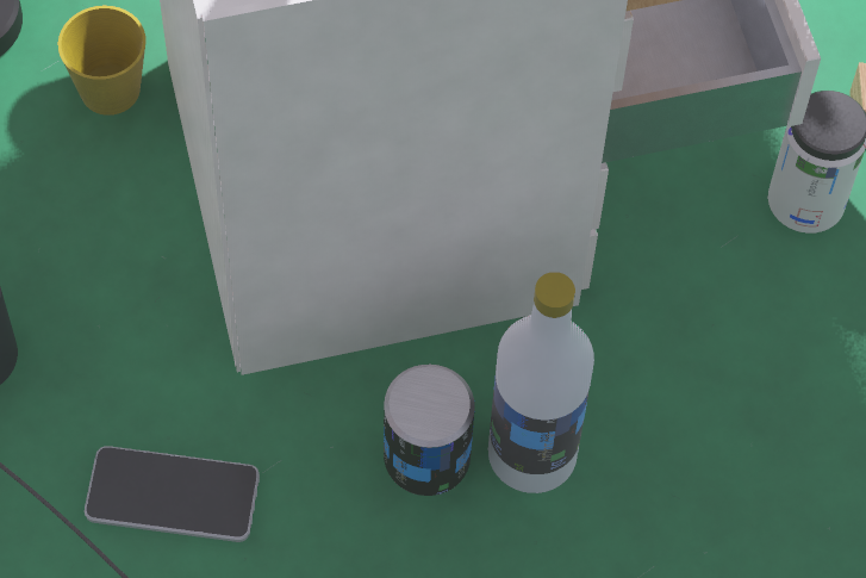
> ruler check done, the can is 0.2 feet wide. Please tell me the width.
0.2 feet
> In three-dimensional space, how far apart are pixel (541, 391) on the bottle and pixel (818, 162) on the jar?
1 foot
